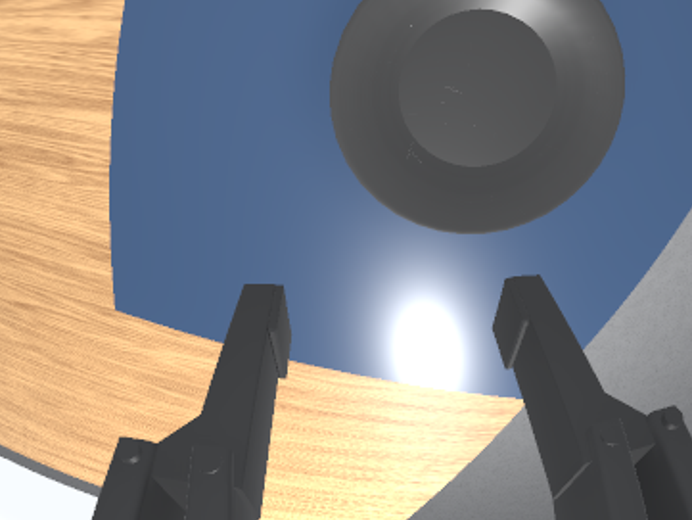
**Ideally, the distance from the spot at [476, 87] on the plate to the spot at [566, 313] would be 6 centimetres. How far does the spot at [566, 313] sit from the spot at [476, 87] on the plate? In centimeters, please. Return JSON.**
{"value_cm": 20.1}

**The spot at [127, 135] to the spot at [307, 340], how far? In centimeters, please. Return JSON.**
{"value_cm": 19.7}

